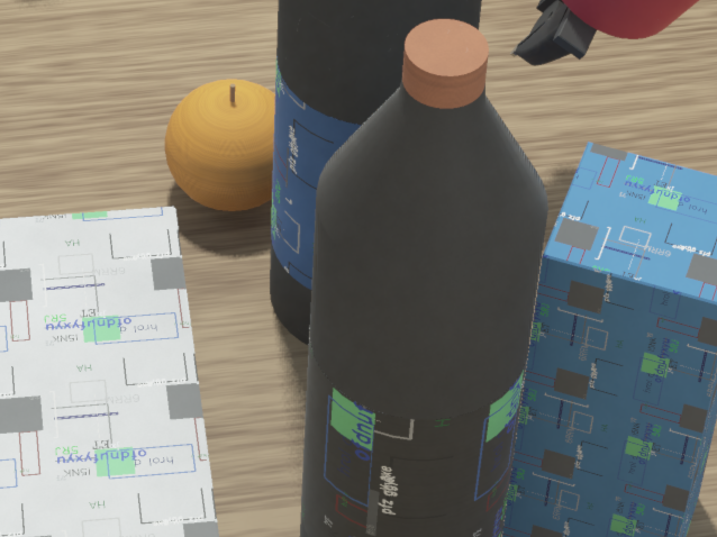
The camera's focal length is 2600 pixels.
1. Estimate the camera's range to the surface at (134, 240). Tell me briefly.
Depth: 1.25 m.
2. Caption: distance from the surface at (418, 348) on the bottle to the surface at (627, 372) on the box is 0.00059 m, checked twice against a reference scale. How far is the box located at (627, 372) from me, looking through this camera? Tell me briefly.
Depth: 1.04 m.
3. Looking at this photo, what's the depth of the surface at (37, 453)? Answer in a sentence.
It's 1.16 m away.
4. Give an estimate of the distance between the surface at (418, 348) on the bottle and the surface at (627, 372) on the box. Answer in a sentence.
That 0.00059 m doesn't fit this picture. I'd estimate 0.104 m.
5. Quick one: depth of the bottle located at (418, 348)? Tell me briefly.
Somewhere near 0.981 m.
